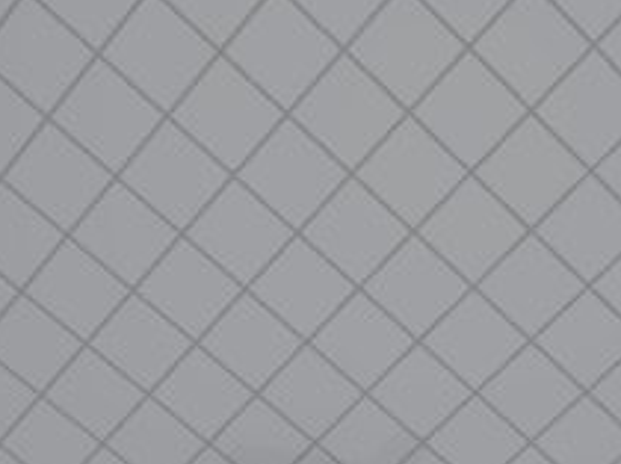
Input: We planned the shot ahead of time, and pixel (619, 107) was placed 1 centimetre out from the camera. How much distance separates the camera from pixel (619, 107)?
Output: That 1 centimetre doesn't fit this picture. I'd estimate 13.6 centimetres.
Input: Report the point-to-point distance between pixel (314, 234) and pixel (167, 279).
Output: 2.9 centimetres.
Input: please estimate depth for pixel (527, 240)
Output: 14.5 centimetres.
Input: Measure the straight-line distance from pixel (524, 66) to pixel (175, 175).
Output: 6.3 centimetres.
